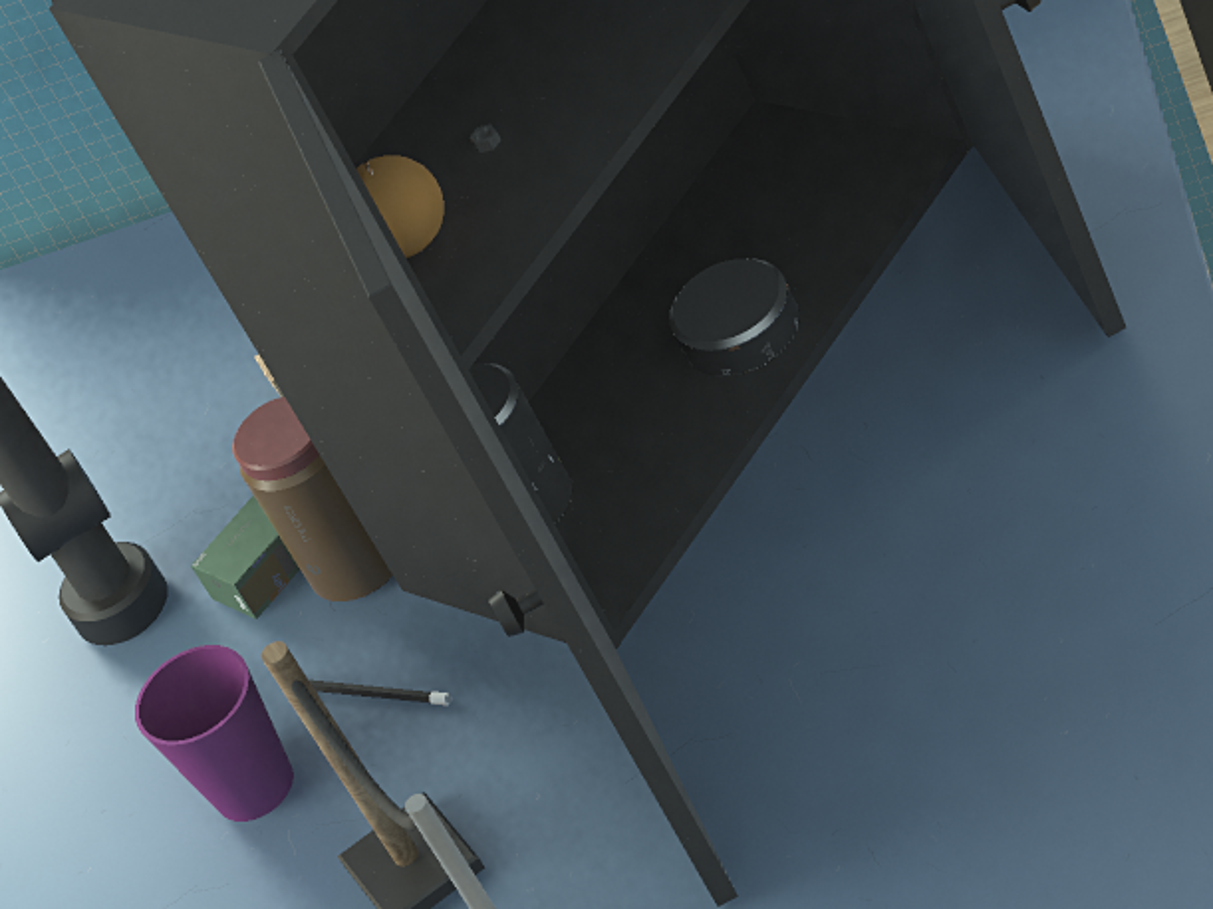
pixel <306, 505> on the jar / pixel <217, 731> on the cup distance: 0.18 m
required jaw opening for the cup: 0.07 m
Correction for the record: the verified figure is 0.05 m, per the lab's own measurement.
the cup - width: 0.05 m
